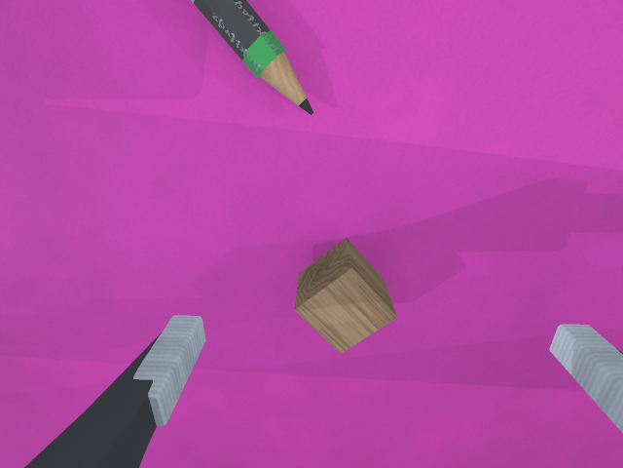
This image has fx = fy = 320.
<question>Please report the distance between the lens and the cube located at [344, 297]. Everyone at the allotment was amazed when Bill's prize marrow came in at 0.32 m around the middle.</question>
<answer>Approximately 0.095 m</answer>
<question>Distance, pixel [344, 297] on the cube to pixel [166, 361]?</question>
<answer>Approximately 0.049 m</answer>
